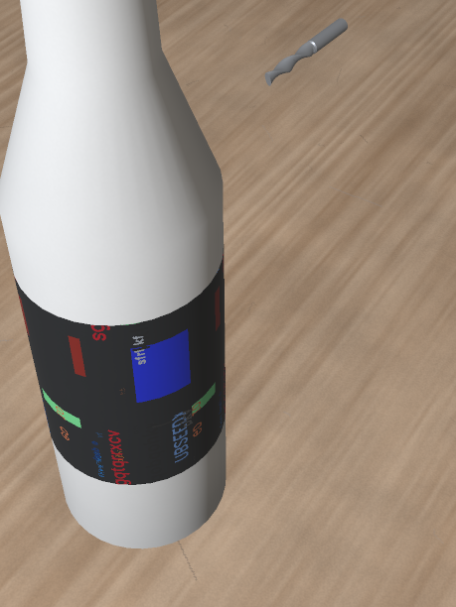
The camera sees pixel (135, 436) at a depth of 290 millimeters.
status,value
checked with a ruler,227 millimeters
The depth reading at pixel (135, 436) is 227 millimeters.
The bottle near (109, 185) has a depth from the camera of 179 millimeters.
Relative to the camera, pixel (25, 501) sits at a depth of 274 millimeters.
